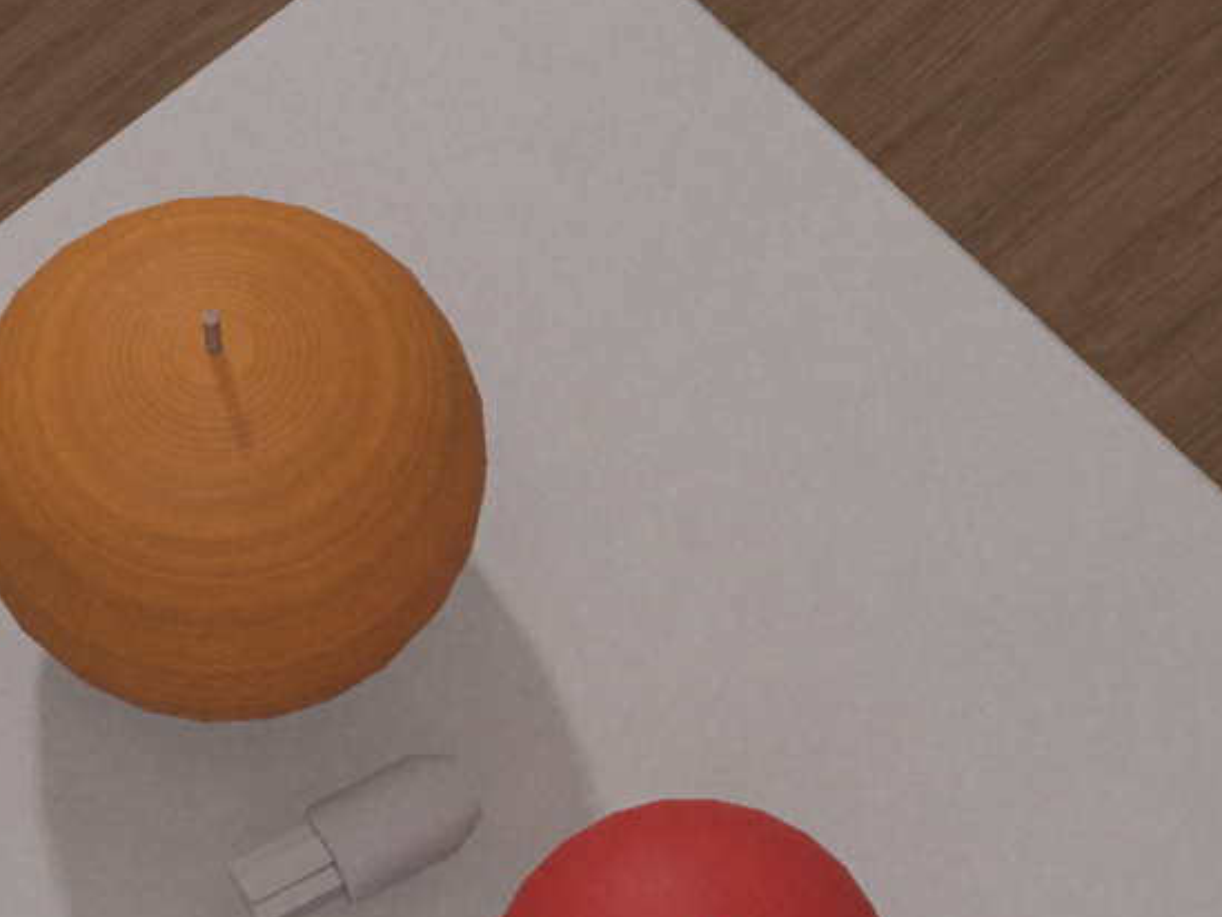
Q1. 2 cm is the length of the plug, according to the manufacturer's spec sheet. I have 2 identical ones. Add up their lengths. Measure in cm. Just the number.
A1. 4

